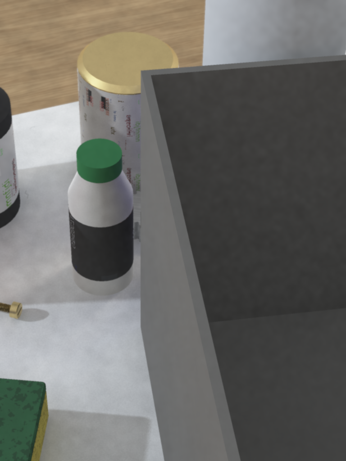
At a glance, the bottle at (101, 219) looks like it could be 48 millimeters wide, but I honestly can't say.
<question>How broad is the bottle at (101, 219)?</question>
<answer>Approximately 43 millimeters</answer>
